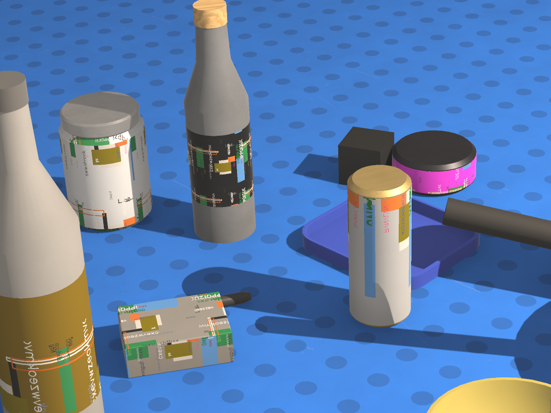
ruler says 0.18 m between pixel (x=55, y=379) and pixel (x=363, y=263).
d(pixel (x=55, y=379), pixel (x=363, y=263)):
0.18 m
